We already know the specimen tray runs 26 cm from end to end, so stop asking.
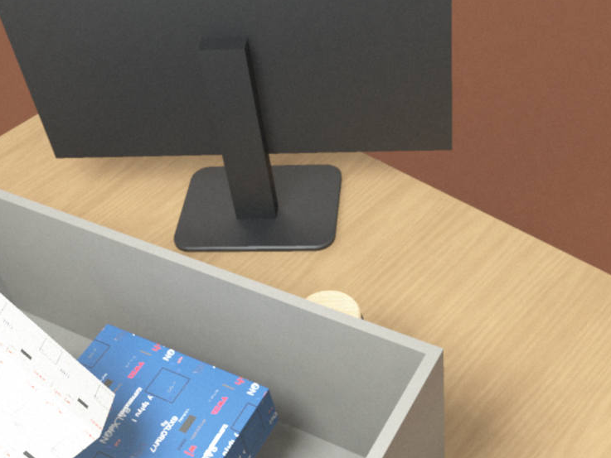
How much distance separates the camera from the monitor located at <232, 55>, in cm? 103
